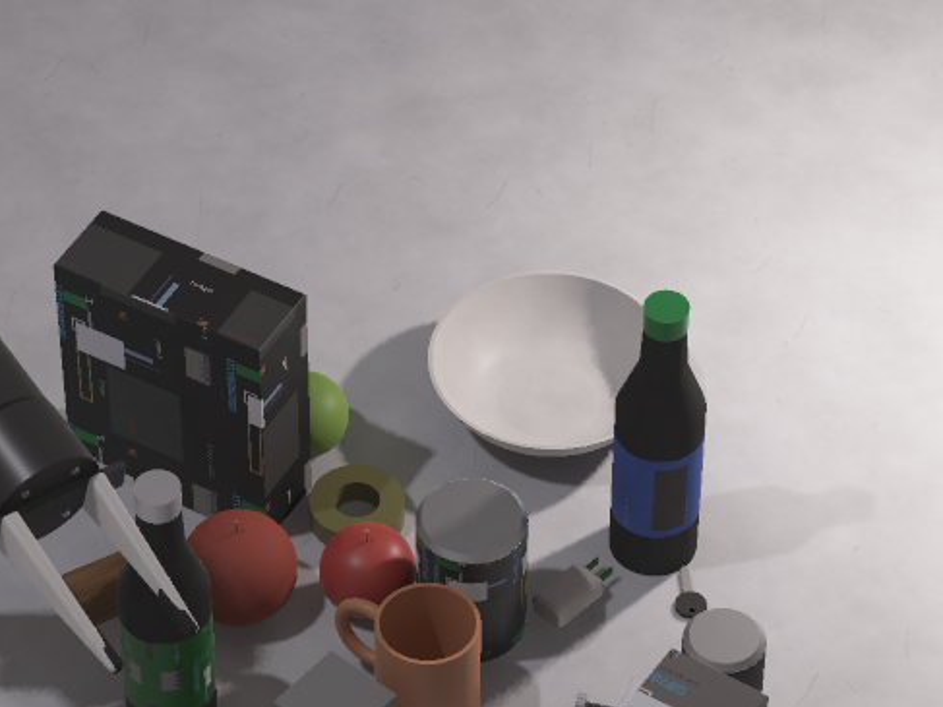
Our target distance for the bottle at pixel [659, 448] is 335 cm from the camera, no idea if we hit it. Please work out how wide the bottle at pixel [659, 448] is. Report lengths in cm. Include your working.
Depth ≈ 294.6 cm
Opposite edges: (613, 431), (702, 435)
Apparent span = √((702 - 613)² + (435 - 431)²) = 89 px
Focal length ≈ 4480 px
Actual span = depth · apparent span / focal length = 294.6 · 89 / 4480 = 5.9 cm
